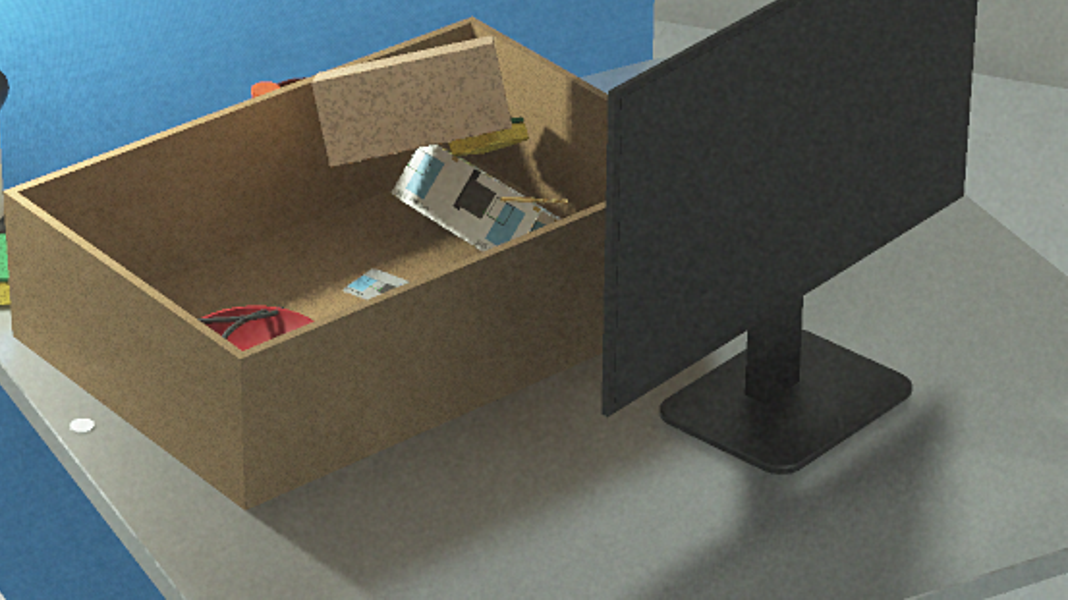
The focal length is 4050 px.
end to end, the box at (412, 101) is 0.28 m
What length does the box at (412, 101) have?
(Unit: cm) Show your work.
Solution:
Physical size = 28.0 cm (given)
So the length is 28.0 cm.
